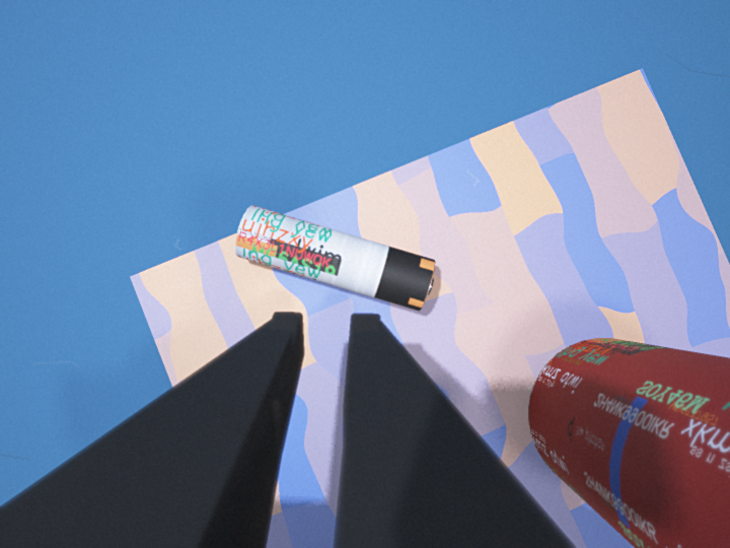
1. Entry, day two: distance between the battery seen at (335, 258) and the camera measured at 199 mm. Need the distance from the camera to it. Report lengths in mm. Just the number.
199
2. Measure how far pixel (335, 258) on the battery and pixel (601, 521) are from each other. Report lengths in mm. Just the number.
161
